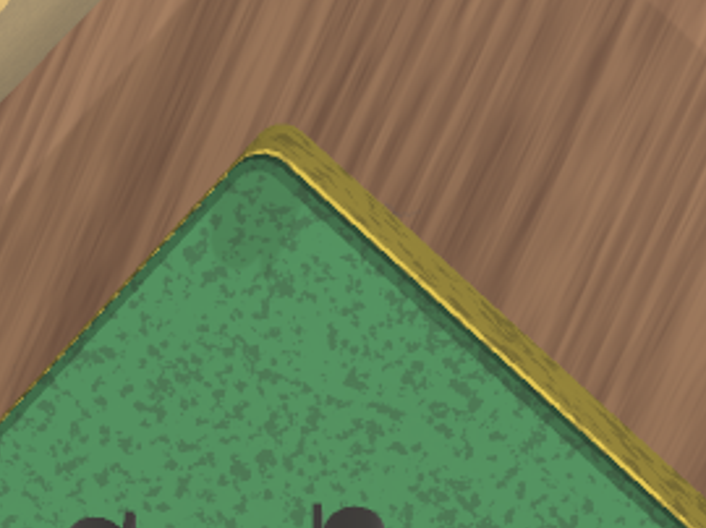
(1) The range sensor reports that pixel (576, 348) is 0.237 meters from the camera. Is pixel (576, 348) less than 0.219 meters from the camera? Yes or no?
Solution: no
